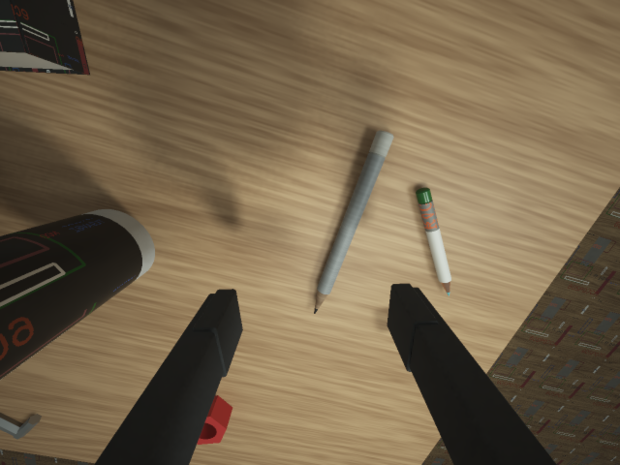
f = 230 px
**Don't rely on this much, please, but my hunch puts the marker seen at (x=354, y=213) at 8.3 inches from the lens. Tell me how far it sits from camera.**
6.4 inches

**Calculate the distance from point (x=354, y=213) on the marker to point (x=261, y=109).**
3.7 inches

